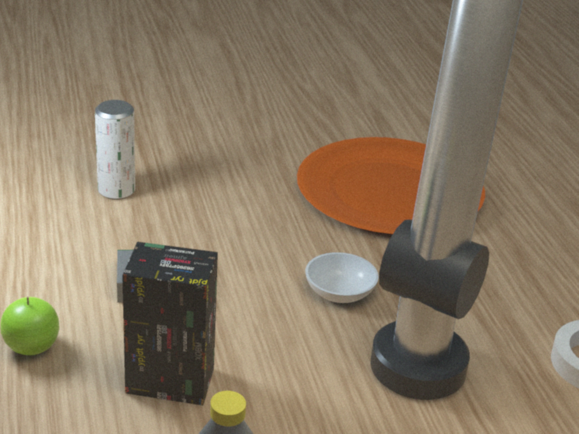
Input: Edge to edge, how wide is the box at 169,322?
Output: 99 millimeters.
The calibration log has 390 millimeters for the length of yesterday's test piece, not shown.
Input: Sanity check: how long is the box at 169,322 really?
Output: 173 millimeters.
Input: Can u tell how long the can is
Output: 140 millimeters.
